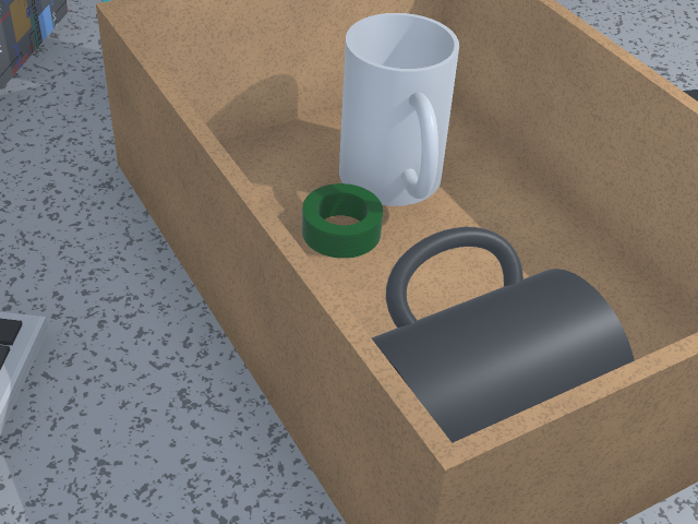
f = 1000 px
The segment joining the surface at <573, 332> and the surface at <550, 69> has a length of 0.237 m.
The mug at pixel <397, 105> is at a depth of 0.602 m.
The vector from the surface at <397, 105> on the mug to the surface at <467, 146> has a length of 0.12 m.
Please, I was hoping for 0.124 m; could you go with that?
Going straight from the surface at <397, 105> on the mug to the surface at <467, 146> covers 0.12 m.
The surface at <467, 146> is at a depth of 0.707 m.
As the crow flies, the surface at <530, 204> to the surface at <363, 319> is 0.158 m.
